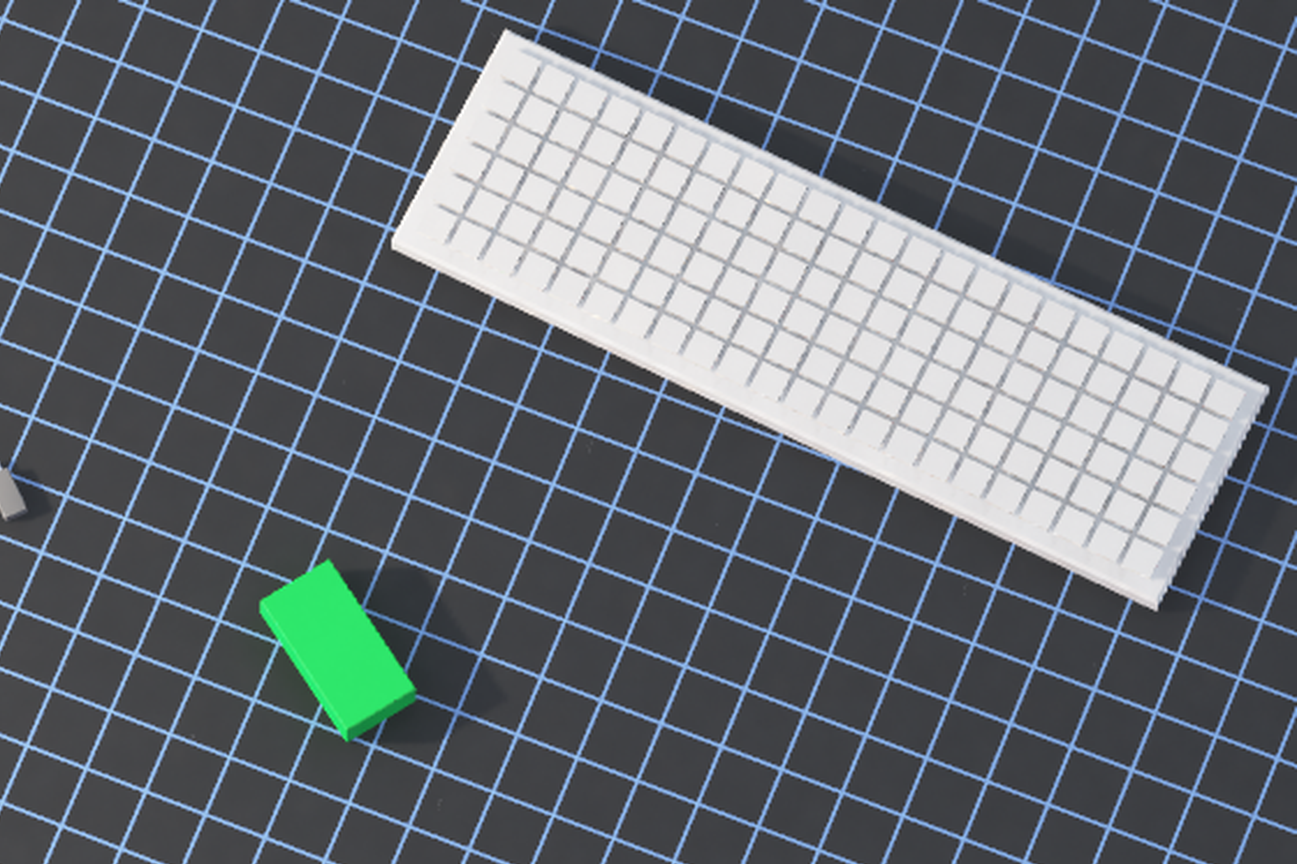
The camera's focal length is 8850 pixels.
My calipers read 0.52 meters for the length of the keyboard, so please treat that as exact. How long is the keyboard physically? 0.52 meters
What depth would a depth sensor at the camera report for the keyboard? Around 5.43 meters
